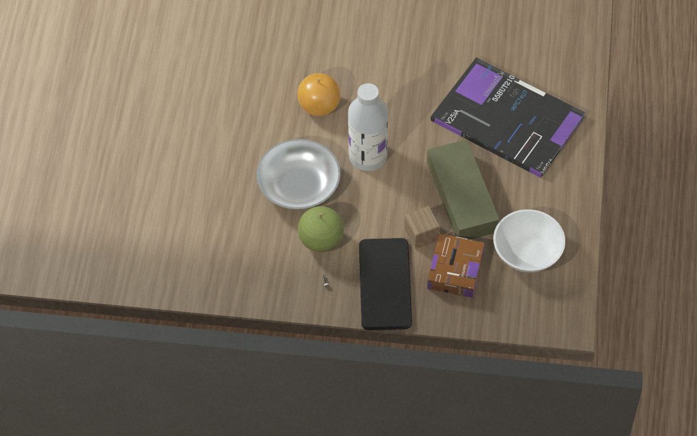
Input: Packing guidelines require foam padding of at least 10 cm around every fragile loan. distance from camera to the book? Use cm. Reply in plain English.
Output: Close to 288 cm.
